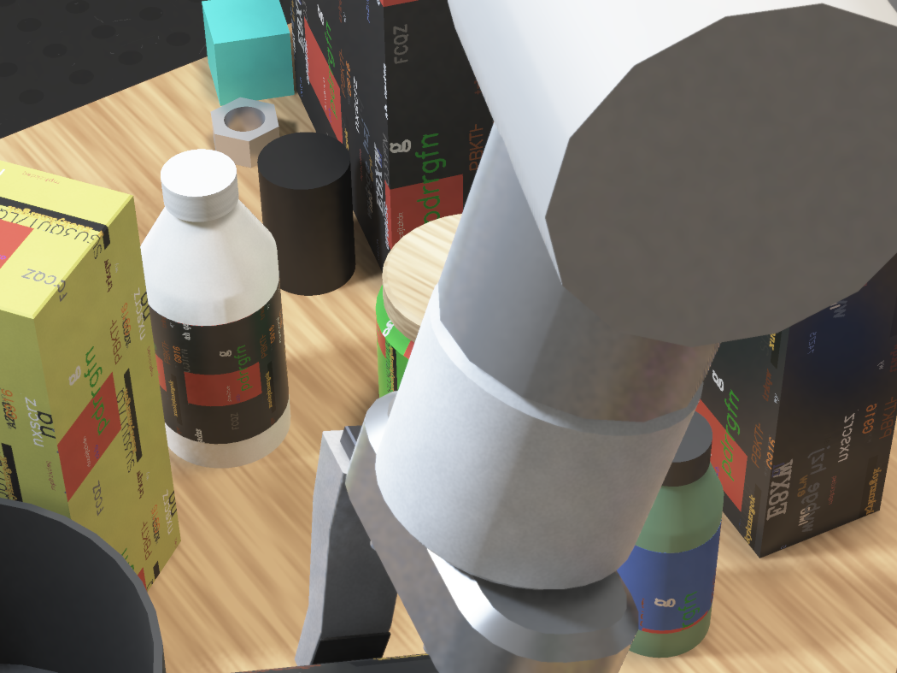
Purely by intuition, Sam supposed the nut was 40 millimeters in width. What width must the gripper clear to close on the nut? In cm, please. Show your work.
Distance ~ 109.5 cm
Endpoints: (214, 135), (278, 129)
Size in the image = sqrt((278 - 214)**2 + (135 - 129)**2) = 64 px
Focal length ~ 2210 px
Physical size = distance * size in the image / focal length = 109.5 * 64 / 2210 = 3.2 cm
